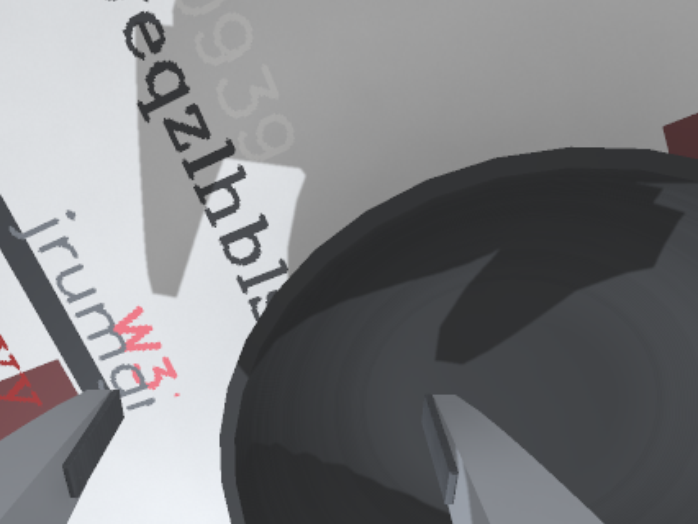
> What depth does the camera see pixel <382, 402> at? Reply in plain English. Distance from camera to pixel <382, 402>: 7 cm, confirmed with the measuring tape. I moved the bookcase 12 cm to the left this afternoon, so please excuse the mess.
7 cm from the camera.
